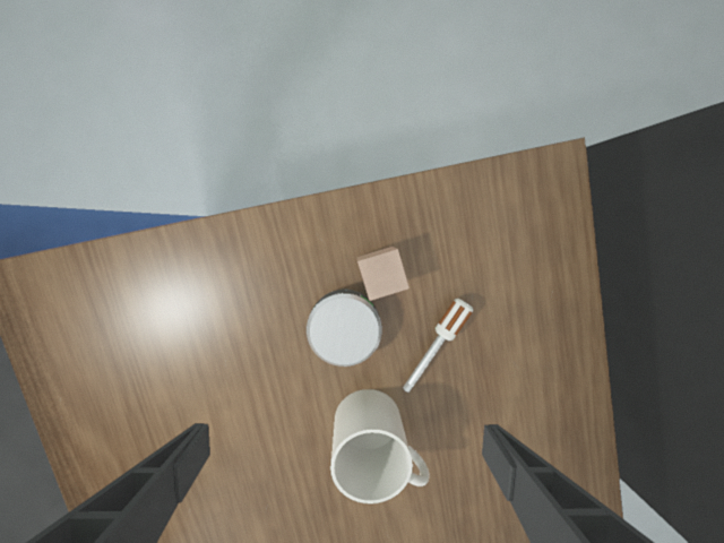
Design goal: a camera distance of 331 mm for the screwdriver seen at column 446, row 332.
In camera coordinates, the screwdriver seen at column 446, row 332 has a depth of 381 mm.
